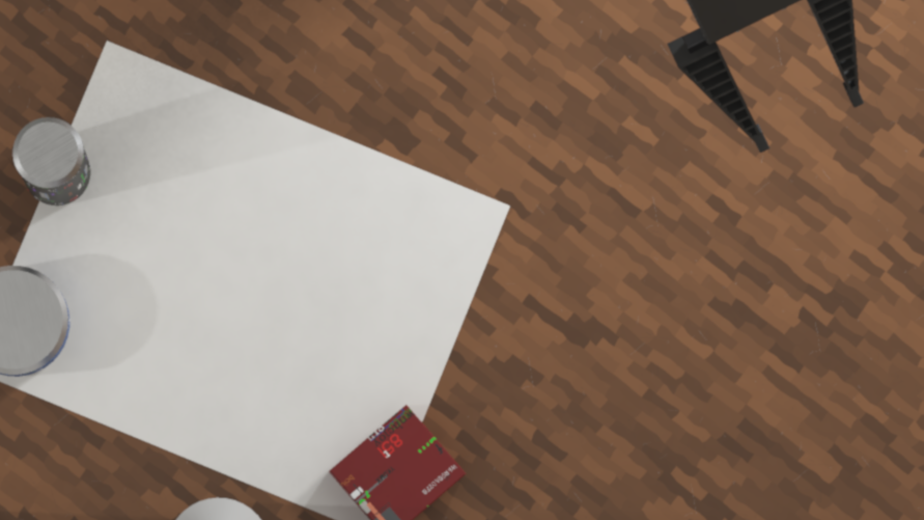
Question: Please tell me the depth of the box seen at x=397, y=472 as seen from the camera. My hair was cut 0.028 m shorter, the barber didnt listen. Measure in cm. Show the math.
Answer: Physical span ≈ 8.0 cm
Edge pixels: (358, 506), (435, 439)
Span in the image = √((435 − 358)² + (506 − 439)²) = 102 px
Focal length ≈ 3260 px
Distance = focal length × physical span / span in the image = 3260 × 8.0 / 102 = 255.7 cm
